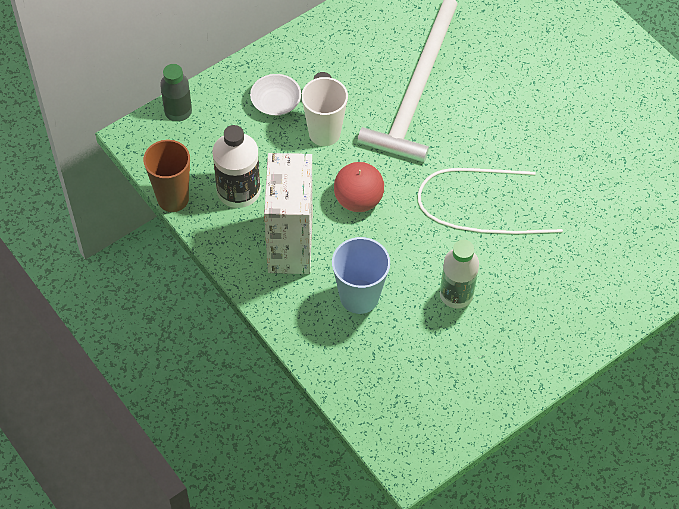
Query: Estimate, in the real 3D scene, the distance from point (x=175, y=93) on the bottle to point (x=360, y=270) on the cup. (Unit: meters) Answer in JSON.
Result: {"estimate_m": 0.41}
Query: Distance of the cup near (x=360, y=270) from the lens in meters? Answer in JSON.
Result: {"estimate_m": 2.21}
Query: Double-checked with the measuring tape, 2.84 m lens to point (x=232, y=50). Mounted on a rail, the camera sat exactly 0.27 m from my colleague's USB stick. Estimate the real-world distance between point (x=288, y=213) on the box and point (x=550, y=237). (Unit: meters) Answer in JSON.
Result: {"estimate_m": 0.45}
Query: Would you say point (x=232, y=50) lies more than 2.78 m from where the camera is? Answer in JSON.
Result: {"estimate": true}
